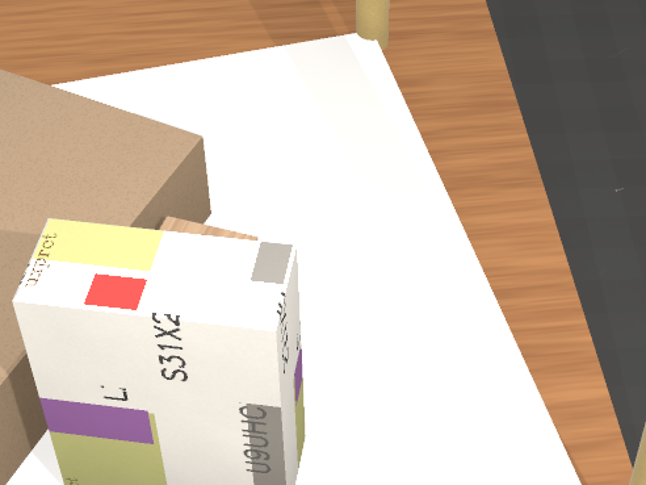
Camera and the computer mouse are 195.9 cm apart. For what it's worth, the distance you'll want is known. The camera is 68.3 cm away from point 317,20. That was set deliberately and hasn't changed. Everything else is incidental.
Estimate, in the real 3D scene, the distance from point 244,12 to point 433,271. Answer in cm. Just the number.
21
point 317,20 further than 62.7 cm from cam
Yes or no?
yes
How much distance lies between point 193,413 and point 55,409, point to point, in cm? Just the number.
4.8
